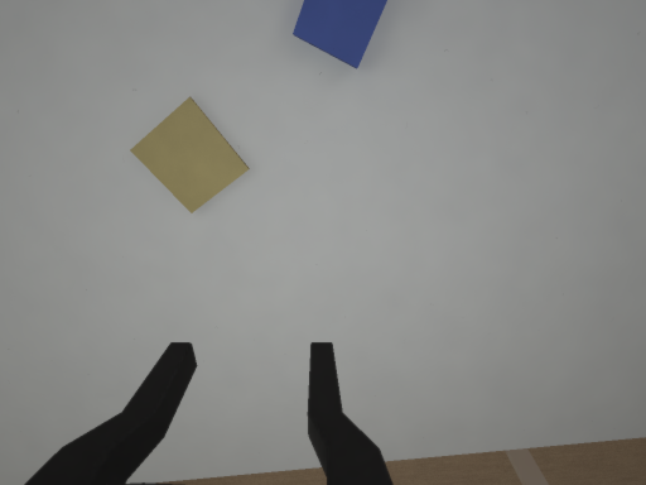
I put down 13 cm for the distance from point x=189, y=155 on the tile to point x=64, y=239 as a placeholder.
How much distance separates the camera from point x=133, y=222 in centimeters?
~29 cm.

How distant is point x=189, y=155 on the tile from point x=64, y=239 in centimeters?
~15.4 cm.

